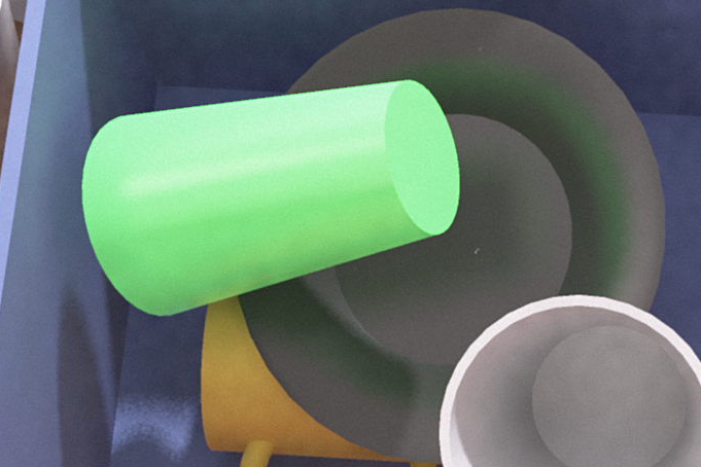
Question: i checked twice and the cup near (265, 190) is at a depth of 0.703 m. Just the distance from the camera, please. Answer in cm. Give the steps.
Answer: Depth = 70.3 cm (given)
No estimate is needed, so the answer is 70.3 cm.
